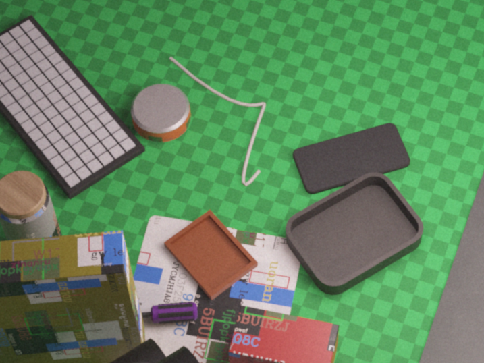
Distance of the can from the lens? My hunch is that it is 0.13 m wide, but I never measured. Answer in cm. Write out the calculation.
Actual span ≈ 8.5 cm
Opposite edges: (131, 113), (190, 113)
Span in pixels = 190 − 131 = 59 px
Focal length ≈ 1340 px
Depth = focal length × actual span / span in pixels = 1340 × 8.5 / 59 = 193.1 cm
